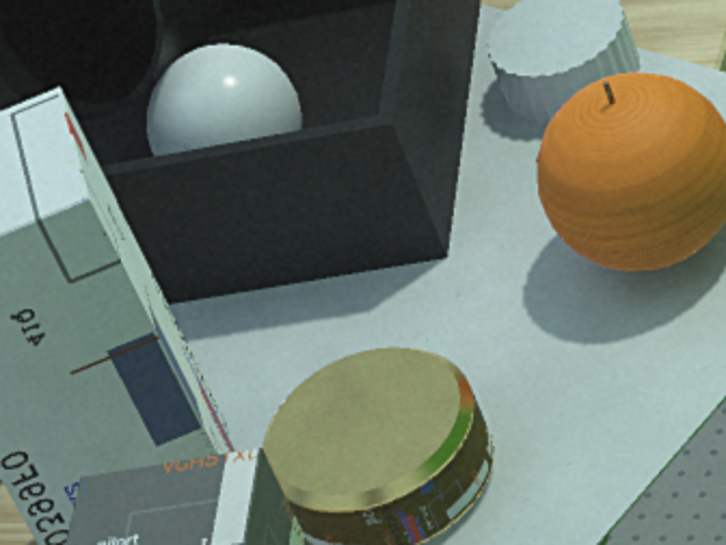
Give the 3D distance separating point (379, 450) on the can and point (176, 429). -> 7.9 cm
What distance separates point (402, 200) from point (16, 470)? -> 22.1 cm
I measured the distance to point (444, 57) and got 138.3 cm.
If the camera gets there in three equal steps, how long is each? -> 46.1 cm
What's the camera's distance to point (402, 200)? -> 131.8 cm
